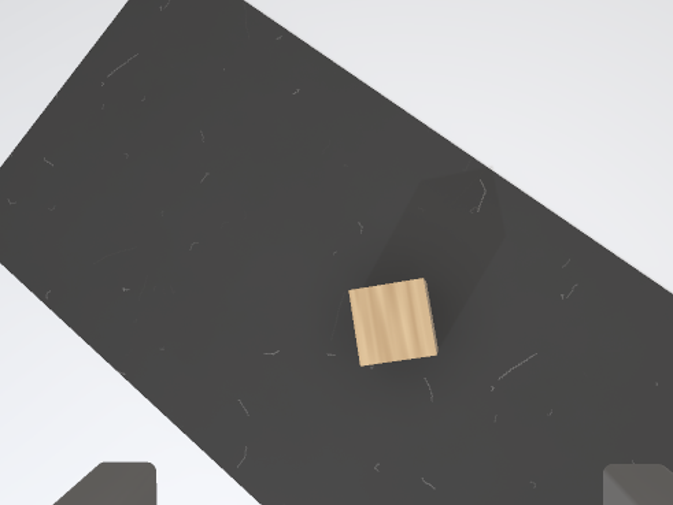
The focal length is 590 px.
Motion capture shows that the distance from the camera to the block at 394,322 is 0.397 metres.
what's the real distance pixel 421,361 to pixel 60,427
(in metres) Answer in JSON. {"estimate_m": 0.298}
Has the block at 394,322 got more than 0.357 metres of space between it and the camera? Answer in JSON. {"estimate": true}
